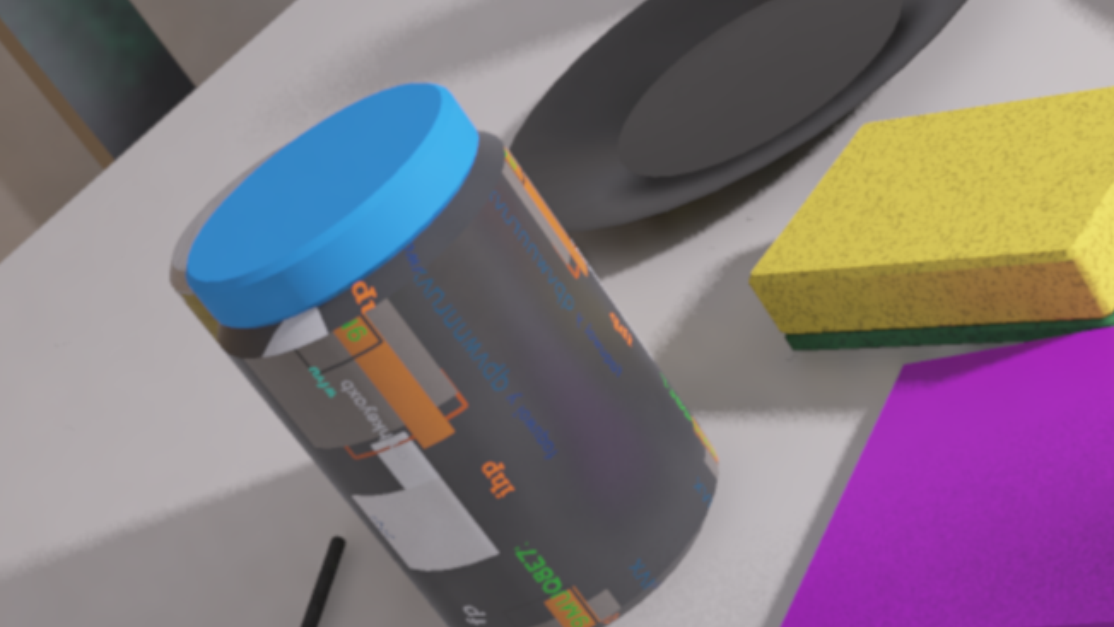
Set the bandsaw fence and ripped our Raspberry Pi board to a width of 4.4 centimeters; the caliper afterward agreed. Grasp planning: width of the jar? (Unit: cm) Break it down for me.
Depth: about 51.8 cm
Edges: (322, 472), (597, 281)
Apparent size = sqrt((597 - 322)^2 + (472 - 281)^2) = 335 px
Focal length: about 2070 px
Real size = depth * apparent size / focal length = 51.8 * 335 / 2070 = 8.4 cm
